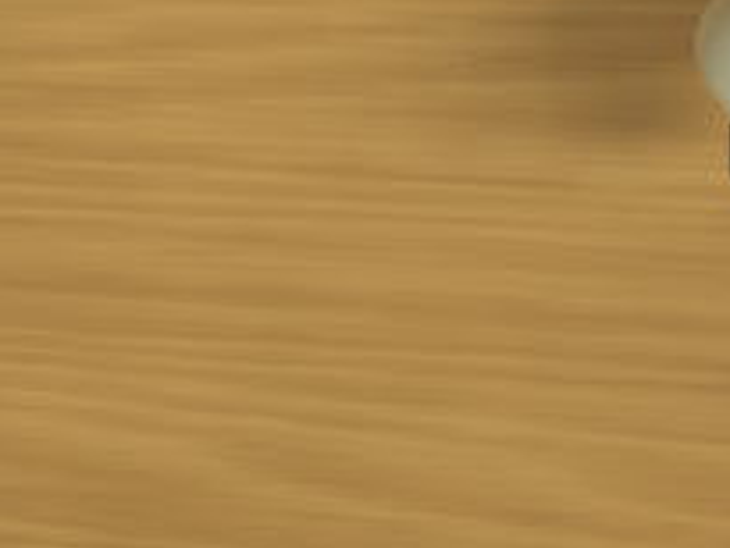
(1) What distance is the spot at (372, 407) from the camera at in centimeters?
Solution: About 34 cm
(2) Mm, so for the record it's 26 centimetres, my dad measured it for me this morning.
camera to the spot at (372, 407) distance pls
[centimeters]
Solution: 26 cm
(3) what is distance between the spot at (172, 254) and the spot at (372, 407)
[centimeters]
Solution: About 4.2 cm
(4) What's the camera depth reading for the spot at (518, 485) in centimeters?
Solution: About 27.3 cm
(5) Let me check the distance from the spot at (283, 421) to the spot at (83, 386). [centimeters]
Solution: About 3 cm
